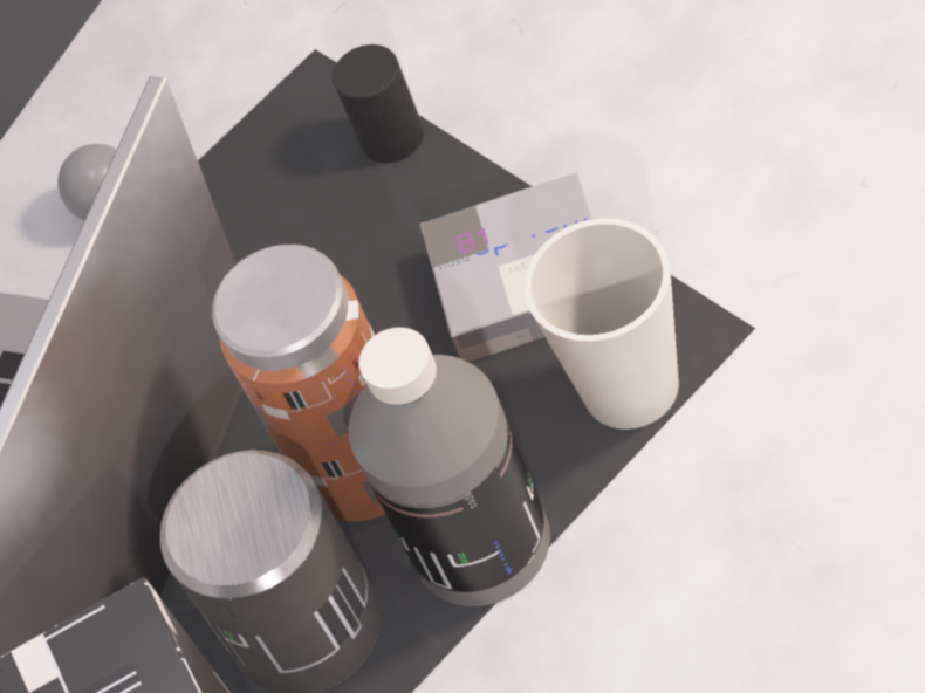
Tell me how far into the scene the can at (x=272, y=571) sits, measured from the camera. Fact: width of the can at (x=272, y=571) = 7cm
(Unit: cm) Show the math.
Actual size ≈ 7.0 cm (from the question)
Edge pixels: (205, 618), (340, 528)
Apparent size = √((340 - 205)² + (618 - 528)²) = 162 px
Focal length ≈ 2310 px
Distance = focal length · actual size / apparent size = 2310 · 7.0 / 162 = 99.8 cm
